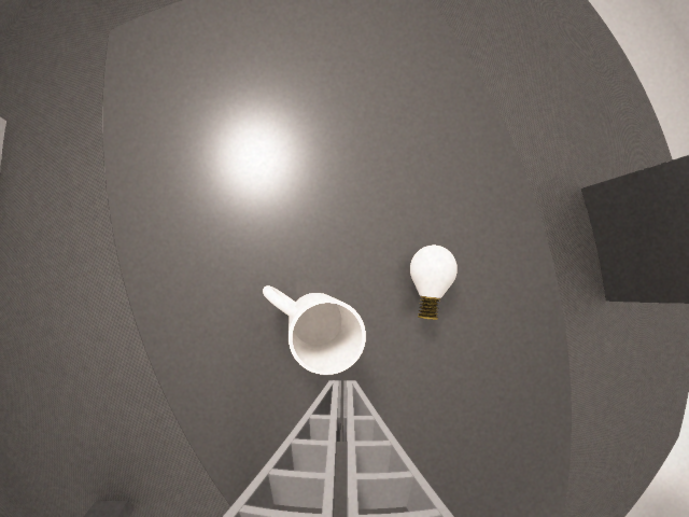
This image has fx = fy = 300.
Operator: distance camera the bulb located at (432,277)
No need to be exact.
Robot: 0.32 meters
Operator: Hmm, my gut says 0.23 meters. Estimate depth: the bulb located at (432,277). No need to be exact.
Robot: 0.32 meters
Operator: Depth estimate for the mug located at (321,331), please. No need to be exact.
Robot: 0.34 meters
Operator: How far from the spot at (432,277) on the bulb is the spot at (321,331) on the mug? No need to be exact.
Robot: 0.14 meters
